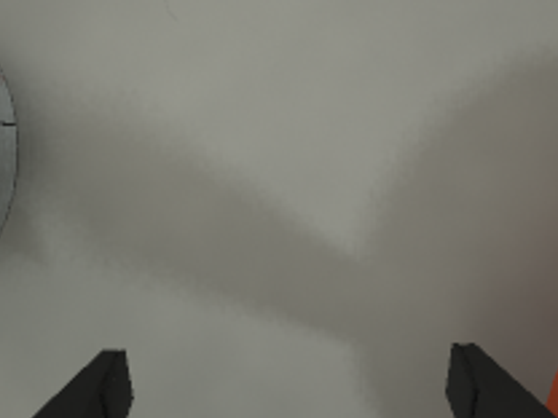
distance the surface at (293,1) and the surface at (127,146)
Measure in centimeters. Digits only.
5.2

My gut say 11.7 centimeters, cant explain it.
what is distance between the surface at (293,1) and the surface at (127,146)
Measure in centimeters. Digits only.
5.2

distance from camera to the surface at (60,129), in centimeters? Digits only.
14.9

